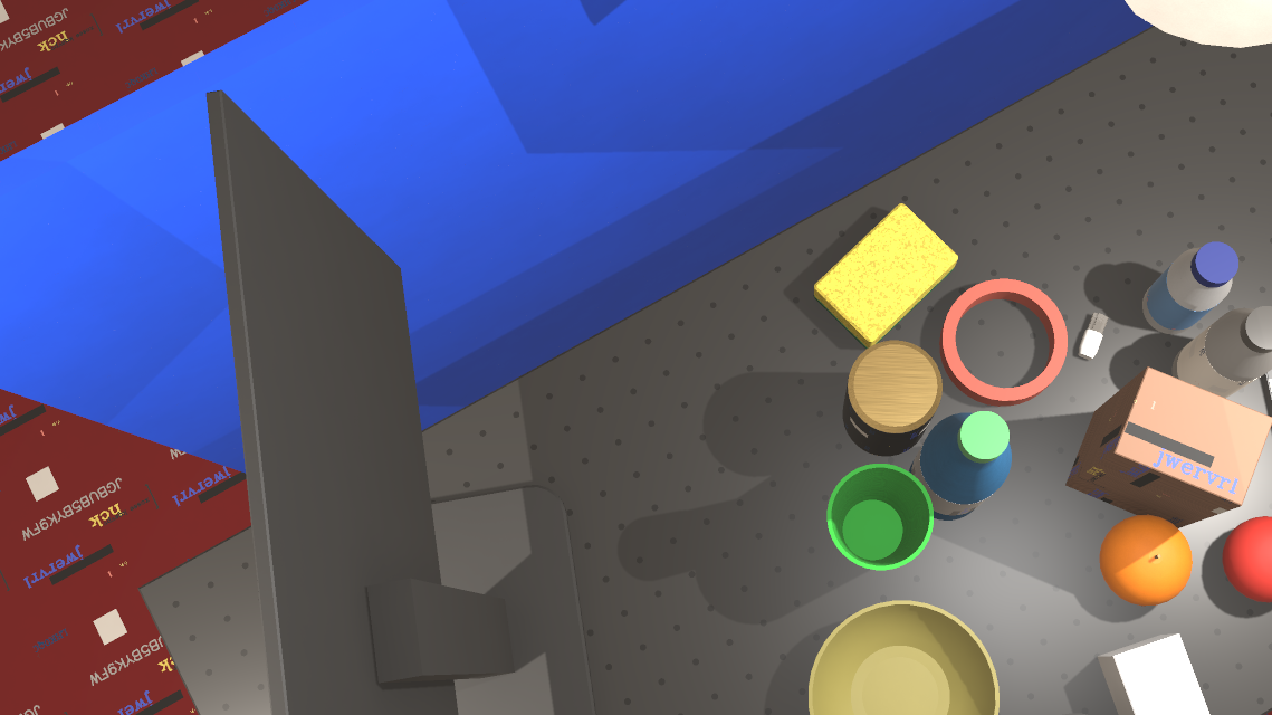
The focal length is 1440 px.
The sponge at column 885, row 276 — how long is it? Roughly 100 mm
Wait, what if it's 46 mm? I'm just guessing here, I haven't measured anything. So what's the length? Roughly 100 mm
